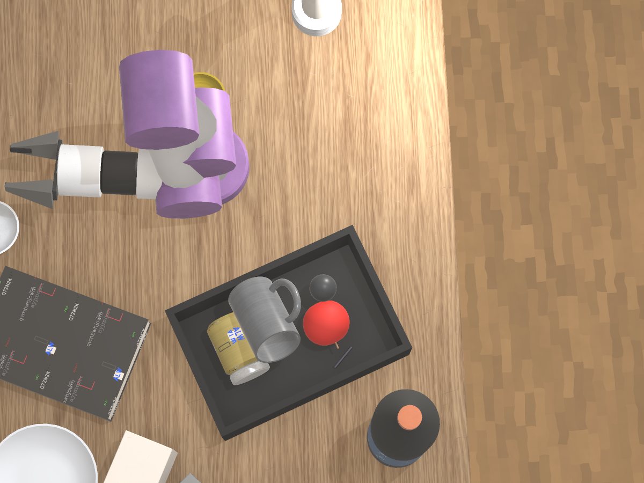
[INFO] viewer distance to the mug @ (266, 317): 6.4 feet
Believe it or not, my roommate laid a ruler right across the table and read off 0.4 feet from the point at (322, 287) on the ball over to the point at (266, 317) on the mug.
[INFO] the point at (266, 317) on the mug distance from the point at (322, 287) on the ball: 0.4 feet
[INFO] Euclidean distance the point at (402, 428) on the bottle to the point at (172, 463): 1.5 feet
